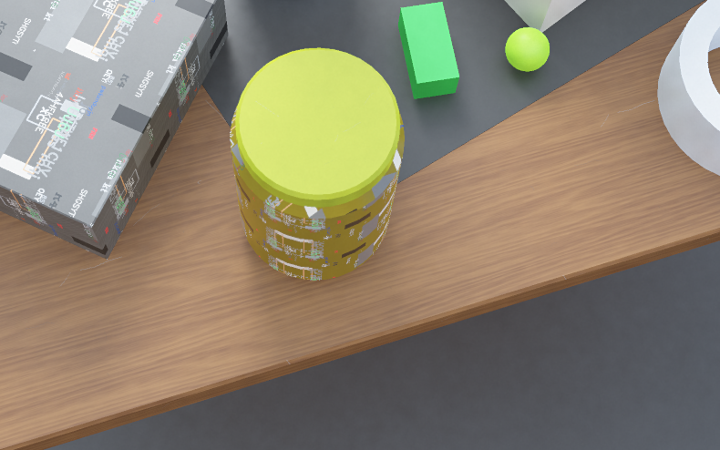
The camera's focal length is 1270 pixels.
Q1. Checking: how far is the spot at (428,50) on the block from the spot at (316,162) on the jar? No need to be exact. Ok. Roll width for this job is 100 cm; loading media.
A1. about 18 cm

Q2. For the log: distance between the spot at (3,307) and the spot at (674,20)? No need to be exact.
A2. about 44 cm

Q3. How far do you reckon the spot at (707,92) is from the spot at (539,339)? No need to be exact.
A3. about 70 cm

